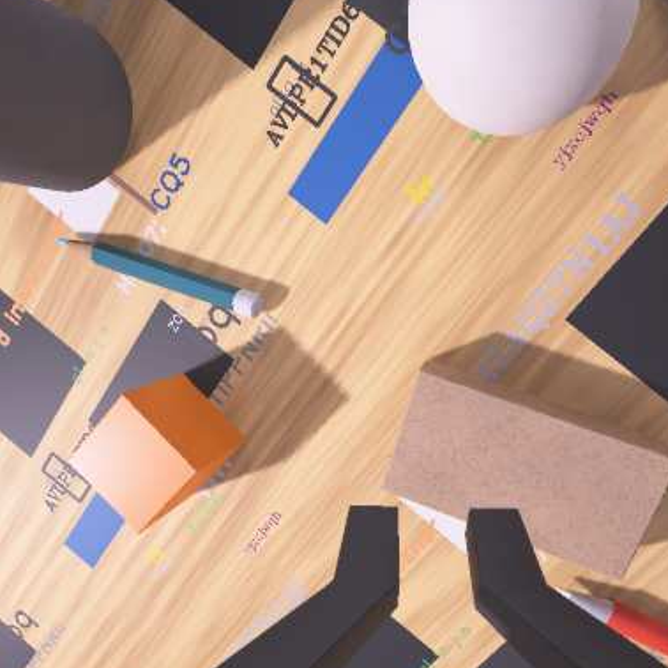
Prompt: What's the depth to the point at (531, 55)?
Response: About 0.148 meters

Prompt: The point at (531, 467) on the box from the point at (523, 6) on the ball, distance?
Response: About 0.144 meters

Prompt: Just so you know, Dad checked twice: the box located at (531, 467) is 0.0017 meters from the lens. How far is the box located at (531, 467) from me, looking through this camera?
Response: Roughly 0.195 meters. The 0.0017 meters figure must have the wrong number or unit.

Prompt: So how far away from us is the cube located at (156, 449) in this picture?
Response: About 0.219 meters

